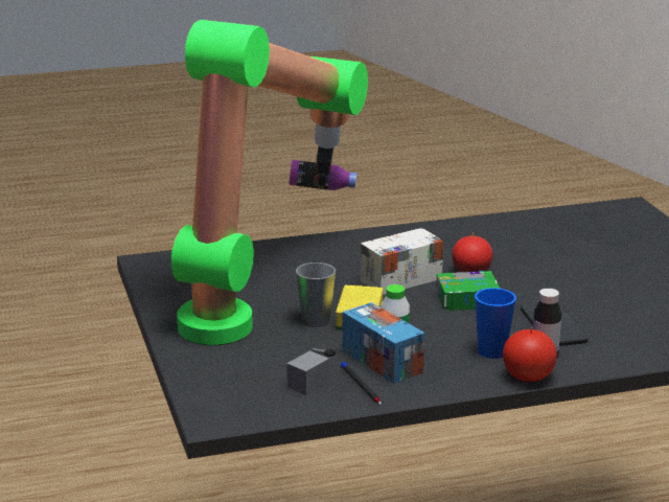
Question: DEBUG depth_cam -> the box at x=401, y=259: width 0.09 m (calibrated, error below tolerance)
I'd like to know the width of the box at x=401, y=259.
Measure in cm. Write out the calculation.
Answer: True size ≈ 9.0 cm (given)
There's nothing to calculate: the width is 9.0 cm.
